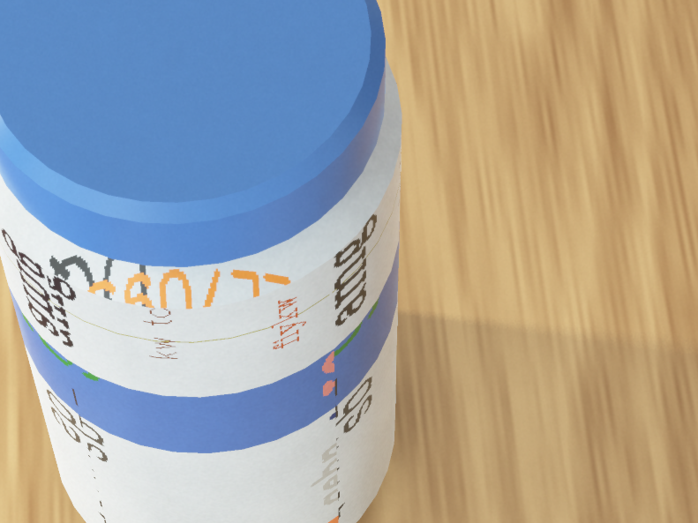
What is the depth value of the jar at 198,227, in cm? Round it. Looks like 29 cm.
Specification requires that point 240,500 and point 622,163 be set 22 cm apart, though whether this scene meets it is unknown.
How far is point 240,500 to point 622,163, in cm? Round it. I'd say 12 cm.
